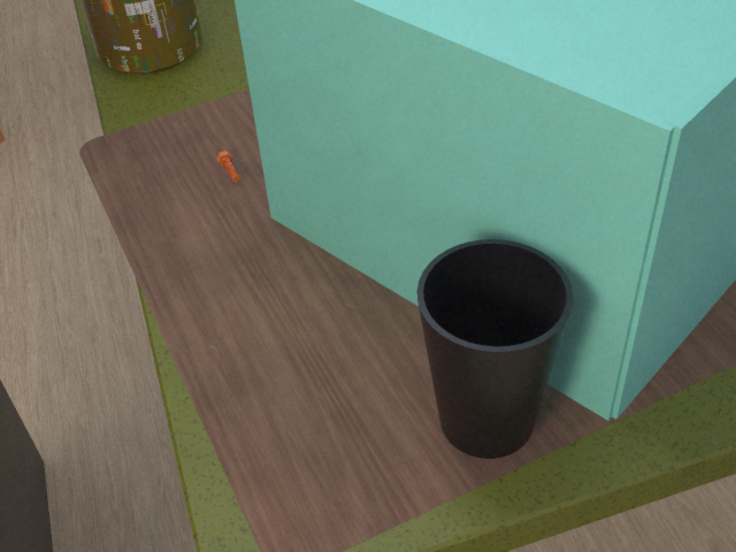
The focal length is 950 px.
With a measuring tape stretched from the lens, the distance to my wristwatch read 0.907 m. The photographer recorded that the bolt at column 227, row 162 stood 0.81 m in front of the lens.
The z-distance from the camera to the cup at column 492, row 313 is 0.597 m.
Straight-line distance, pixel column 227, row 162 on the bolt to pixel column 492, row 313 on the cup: 0.315 m.
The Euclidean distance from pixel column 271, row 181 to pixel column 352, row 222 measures 0.085 m.
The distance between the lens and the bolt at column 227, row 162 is 0.81 m.
